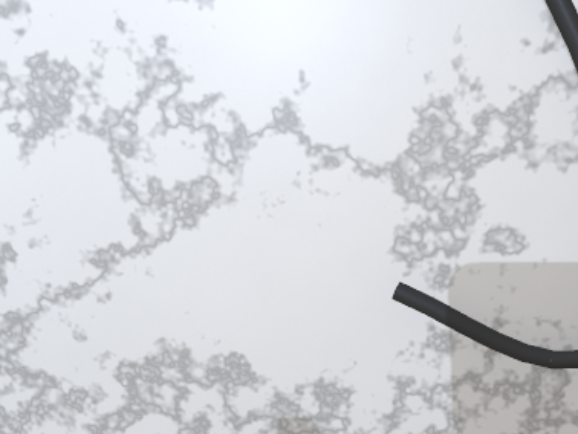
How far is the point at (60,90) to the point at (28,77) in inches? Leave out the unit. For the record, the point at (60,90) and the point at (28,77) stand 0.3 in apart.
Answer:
0.3
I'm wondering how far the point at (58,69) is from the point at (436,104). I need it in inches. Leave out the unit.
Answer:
3.4
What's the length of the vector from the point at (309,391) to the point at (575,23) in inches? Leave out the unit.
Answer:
4.2
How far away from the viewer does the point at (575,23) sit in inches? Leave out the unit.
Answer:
4.5
